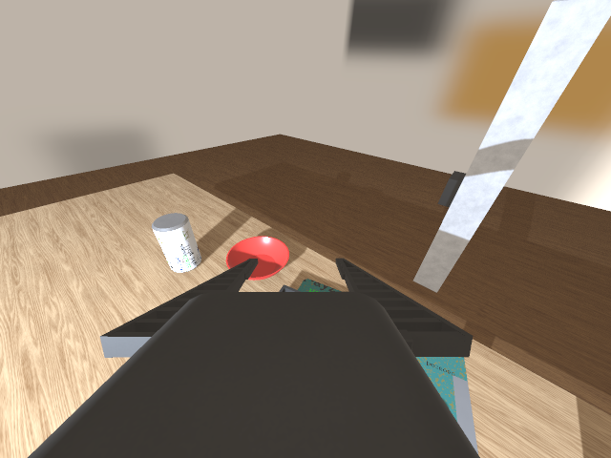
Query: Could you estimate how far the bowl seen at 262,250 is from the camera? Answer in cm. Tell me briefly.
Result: Depth: 53cm.
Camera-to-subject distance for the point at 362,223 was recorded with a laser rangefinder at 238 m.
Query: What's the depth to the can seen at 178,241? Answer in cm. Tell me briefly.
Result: 43cm, roughly.
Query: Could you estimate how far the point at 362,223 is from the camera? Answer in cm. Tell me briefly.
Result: It looks closer to 238cm, so I'd double-check that 238 m.
